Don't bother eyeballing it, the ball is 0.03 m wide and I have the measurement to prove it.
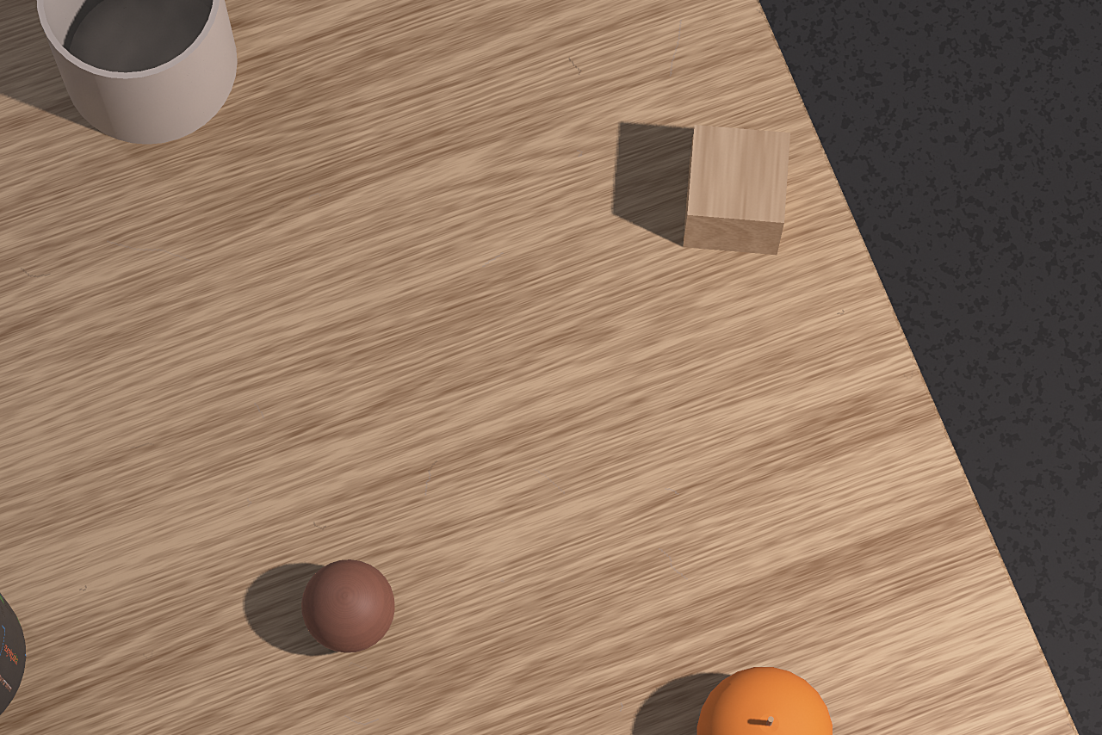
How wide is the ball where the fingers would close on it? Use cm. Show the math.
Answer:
True span = 3.0 cm (your figure)
Answer: 3.0 cm
